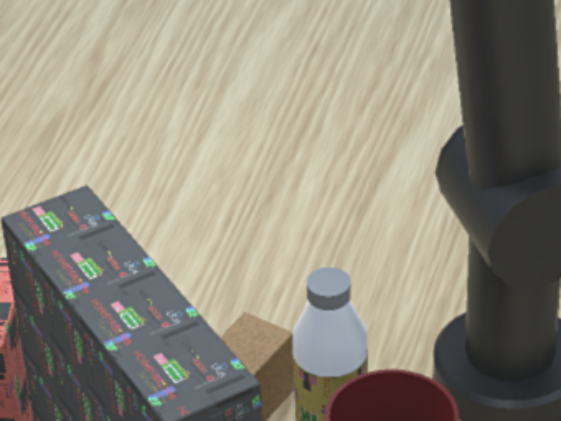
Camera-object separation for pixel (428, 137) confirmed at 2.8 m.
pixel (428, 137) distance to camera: 2.8 m
